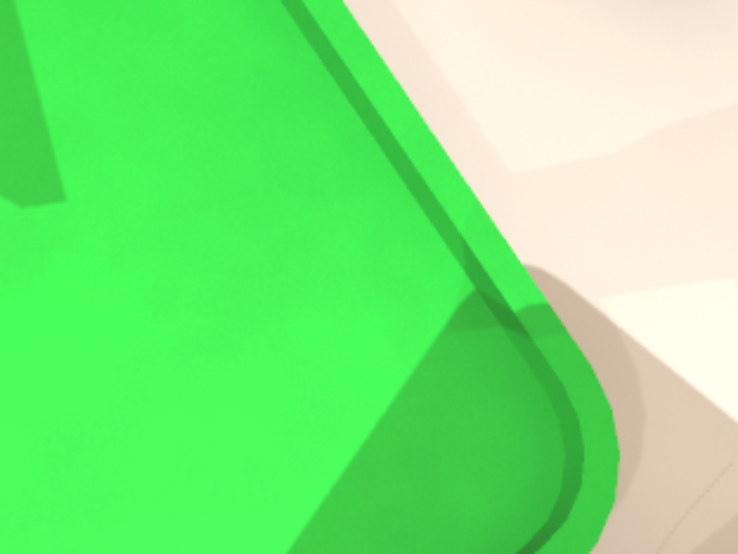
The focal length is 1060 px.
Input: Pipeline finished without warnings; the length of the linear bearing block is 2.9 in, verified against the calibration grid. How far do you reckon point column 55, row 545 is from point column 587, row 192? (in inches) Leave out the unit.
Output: 5.4
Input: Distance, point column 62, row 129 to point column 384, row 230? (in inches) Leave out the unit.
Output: 2.7
